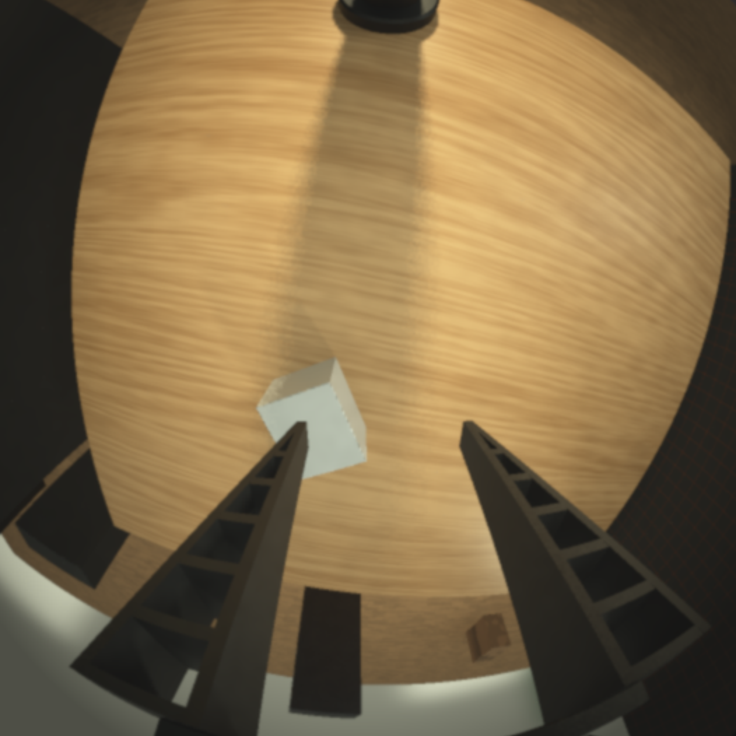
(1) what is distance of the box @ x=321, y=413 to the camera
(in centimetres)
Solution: 23.4 cm
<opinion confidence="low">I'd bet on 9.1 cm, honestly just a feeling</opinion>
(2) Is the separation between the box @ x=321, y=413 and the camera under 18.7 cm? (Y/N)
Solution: N
